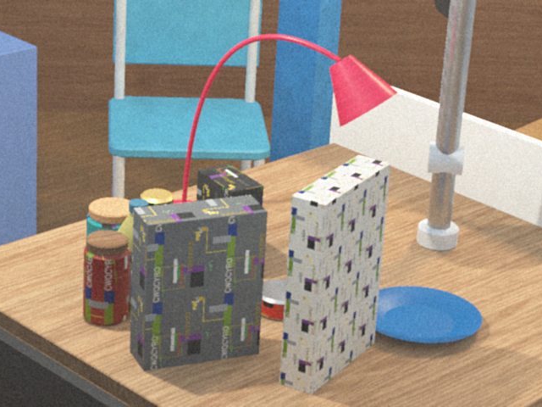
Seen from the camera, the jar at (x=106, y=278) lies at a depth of 8.3 ft.
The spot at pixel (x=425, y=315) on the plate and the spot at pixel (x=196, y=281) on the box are 1.4 ft apart.
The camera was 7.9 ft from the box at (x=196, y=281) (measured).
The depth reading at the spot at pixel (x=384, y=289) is 8.8 ft.
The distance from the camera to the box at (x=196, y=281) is 7.9 ft.
